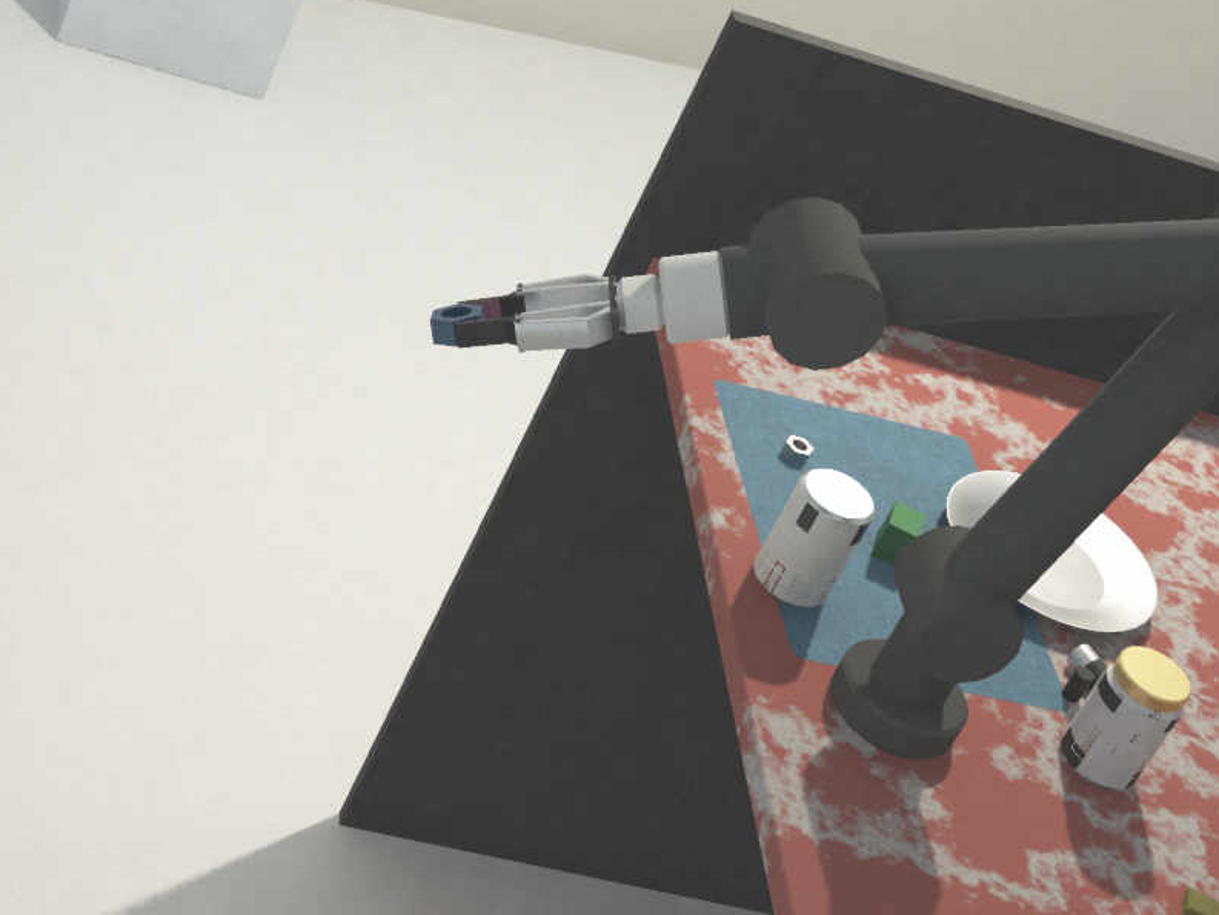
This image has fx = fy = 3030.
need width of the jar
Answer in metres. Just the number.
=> 0.07
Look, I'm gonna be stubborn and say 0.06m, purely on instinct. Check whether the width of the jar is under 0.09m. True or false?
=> true
